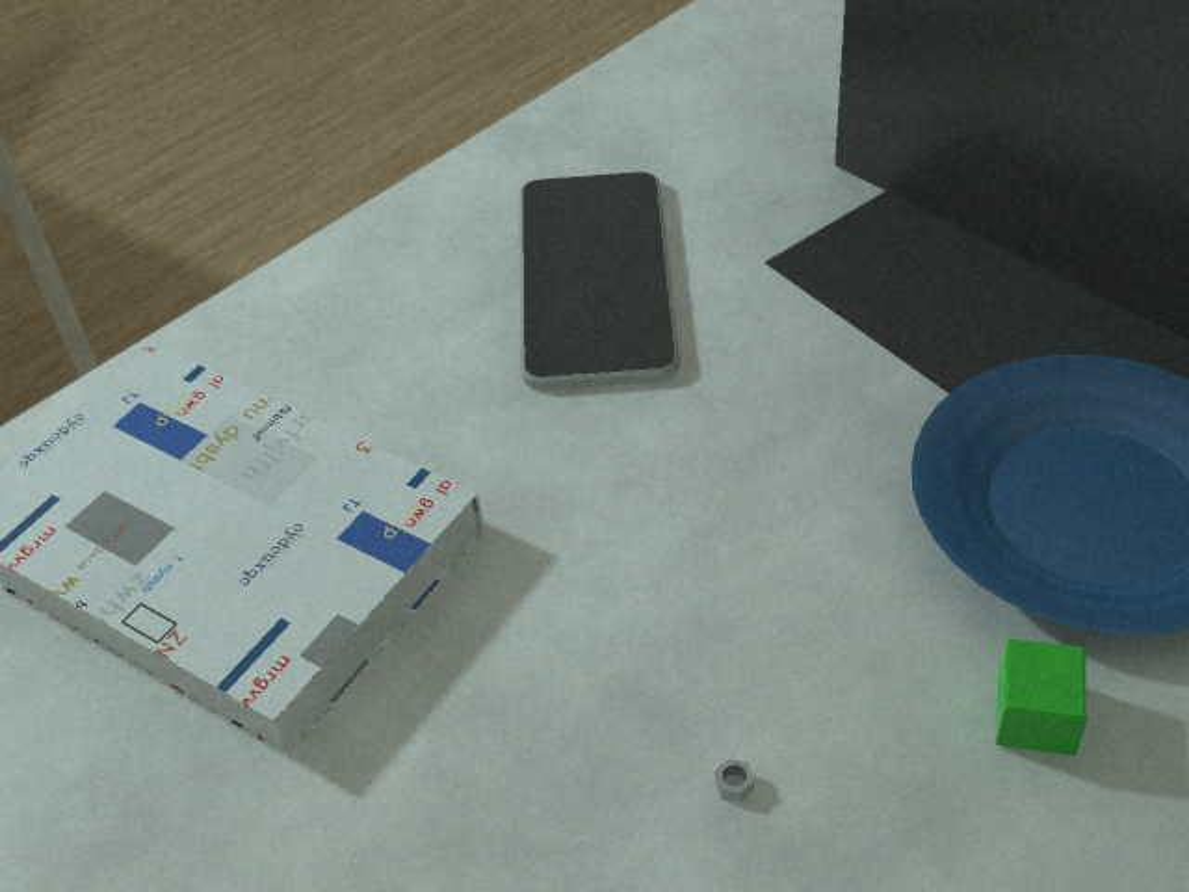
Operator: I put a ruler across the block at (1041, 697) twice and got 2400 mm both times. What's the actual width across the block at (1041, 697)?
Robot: That 2400 mm doesn't fit this picture. I'd estimate 31 mm.
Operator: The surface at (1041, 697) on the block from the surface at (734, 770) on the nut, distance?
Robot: 112 mm.
